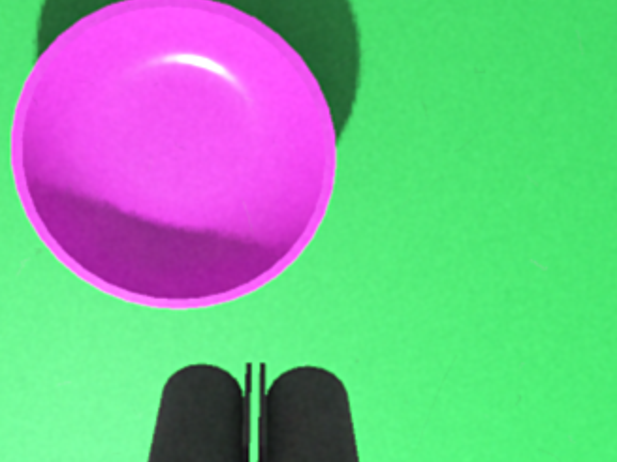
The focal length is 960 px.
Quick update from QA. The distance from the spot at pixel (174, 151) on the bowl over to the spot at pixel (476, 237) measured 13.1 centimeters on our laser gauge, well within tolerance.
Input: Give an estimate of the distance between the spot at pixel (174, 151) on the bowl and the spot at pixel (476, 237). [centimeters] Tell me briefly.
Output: 13.1 centimeters
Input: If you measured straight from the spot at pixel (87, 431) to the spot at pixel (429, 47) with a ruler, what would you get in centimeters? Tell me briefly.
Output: Straight line: 22.4 centimeters.
